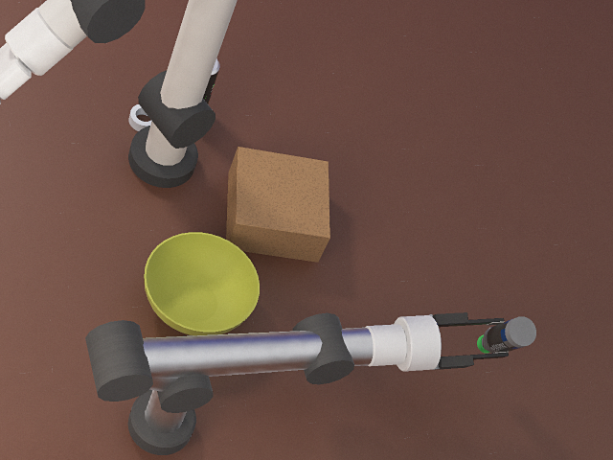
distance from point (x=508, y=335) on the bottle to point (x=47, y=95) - 3 ft
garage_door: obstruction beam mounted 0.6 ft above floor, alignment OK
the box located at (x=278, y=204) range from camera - 6.6 ft
